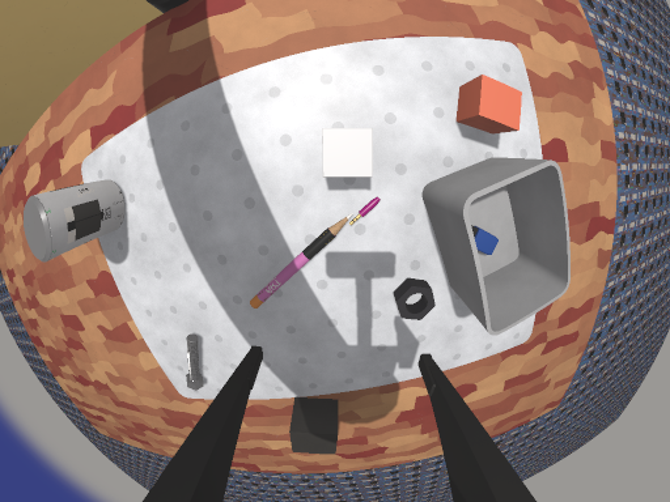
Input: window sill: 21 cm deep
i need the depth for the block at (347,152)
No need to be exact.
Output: 19 cm
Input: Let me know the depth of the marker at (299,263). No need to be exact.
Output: 25 cm
